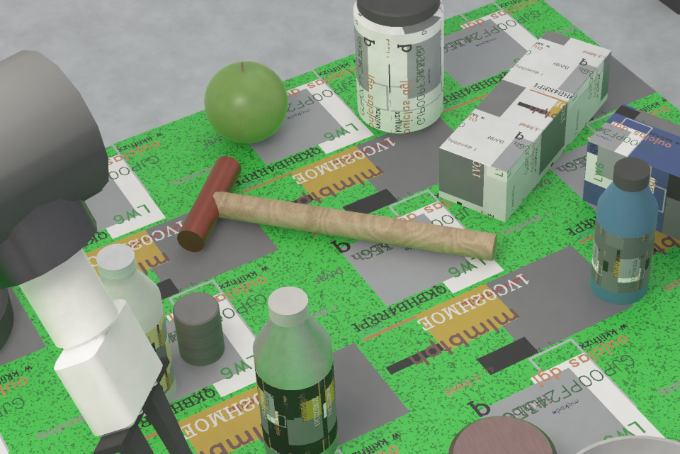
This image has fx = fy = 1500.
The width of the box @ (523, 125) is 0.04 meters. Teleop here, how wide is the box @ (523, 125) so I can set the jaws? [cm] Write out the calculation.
True size ≈ 4.0 cm (as stated)
So the width is 4.0 cm.
